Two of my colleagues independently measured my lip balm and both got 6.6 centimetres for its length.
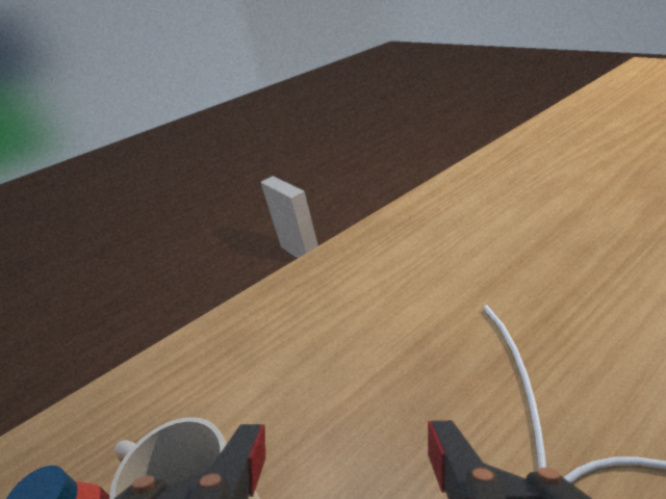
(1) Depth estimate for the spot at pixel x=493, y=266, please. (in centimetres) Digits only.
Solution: 46.4
